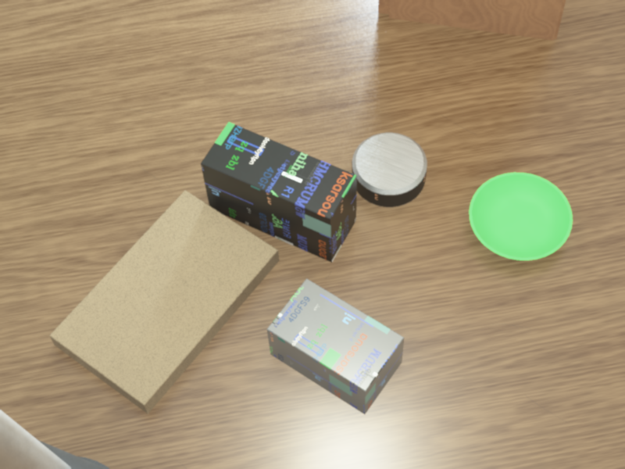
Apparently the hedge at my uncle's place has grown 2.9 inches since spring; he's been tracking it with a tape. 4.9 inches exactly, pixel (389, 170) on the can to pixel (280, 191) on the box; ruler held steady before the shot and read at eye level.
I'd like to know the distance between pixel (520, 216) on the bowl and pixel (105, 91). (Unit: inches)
17.4 inches.

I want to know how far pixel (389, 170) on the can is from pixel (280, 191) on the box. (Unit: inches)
4.9 inches.

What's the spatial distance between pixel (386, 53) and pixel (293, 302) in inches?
13.2 inches.

